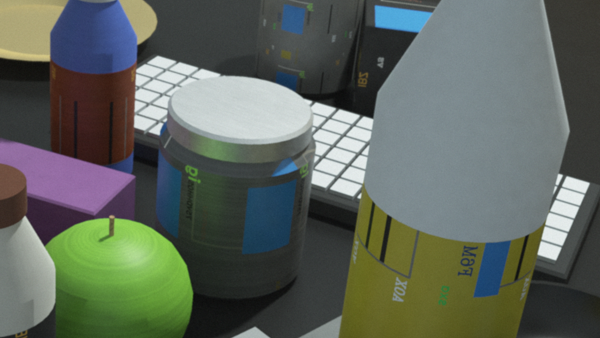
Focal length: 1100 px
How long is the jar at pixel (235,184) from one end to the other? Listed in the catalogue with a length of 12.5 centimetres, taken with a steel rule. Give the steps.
Actual size = 12.5 cm (as stated)
Answer: 12.5 cm
